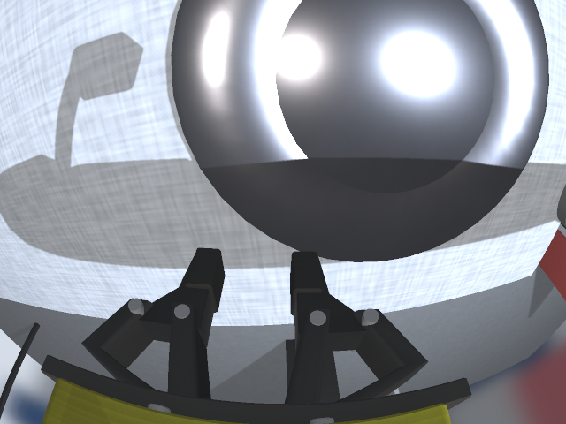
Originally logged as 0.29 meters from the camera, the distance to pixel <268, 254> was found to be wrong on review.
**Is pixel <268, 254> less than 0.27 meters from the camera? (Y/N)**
Y

